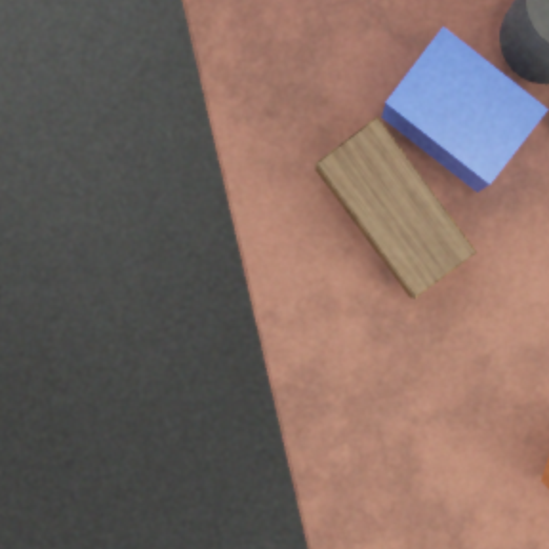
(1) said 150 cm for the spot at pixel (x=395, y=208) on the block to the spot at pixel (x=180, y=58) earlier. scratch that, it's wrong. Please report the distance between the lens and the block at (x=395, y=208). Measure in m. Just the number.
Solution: 0.397
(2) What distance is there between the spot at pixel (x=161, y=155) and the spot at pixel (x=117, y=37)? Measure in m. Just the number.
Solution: 0.19
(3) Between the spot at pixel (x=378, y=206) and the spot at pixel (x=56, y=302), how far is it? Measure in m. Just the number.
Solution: 1.032
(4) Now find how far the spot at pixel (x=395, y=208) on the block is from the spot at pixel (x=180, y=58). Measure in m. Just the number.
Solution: 1.014
